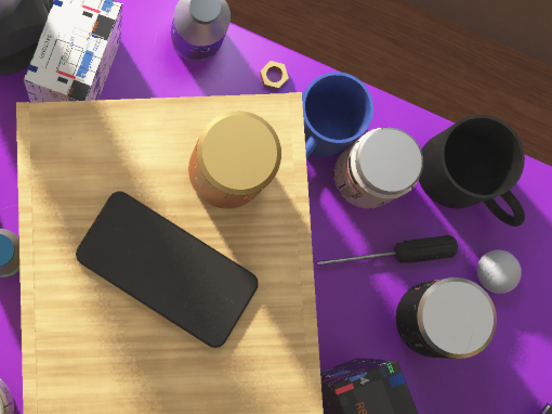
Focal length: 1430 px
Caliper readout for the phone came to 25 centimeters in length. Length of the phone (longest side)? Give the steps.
True span = 25.0 cm (from the question)
There's nothing to calculate: the length is 25.0 cm.
